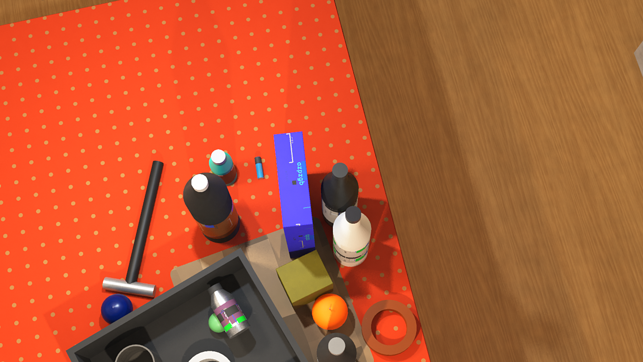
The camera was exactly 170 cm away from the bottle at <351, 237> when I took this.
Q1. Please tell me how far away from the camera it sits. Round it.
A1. 170 cm.

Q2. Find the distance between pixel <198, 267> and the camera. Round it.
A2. 191 cm.

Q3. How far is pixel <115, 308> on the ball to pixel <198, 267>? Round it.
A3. 20 cm.

